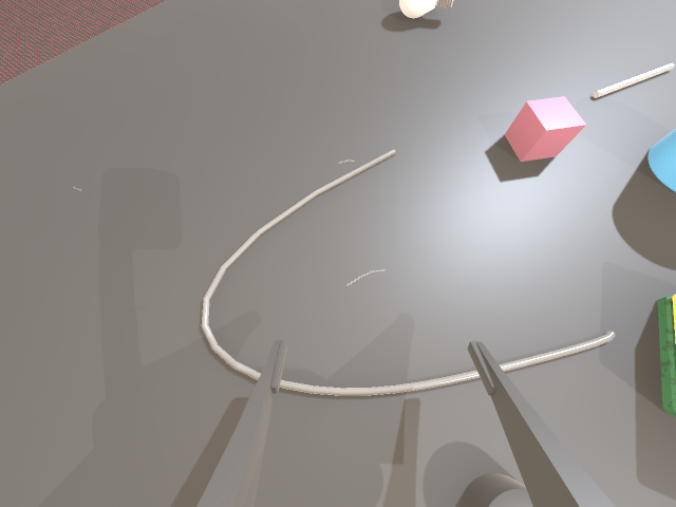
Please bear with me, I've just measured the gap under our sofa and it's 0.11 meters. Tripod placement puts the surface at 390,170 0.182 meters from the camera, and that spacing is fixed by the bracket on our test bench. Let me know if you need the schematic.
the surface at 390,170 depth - 0.182 meters
